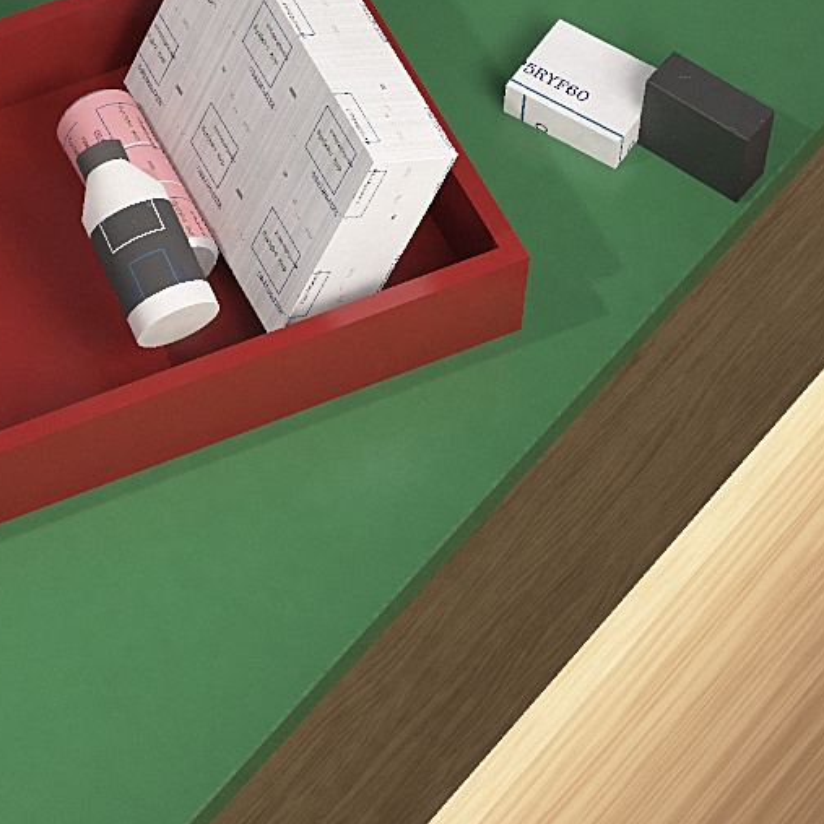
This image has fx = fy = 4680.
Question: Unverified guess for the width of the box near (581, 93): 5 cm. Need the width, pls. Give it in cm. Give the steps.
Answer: Depth ≈ 296.1 cm
Endpoints: (525, 61), (639, 120)
Apparent span = √((639 - 525)² + (120 - 61)²) = 128 px
Physical span = depth × apparent span / focal length = 296.1 × 128 / 4680 = 8.1 cm
